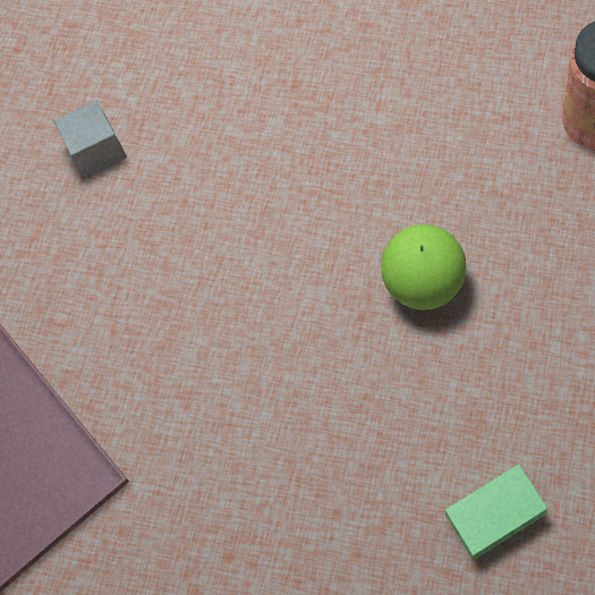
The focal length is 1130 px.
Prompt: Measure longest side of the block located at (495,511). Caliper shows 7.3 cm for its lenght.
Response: According to the information above, 7.3 cm.

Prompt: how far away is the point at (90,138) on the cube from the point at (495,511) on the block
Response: 50.8 cm

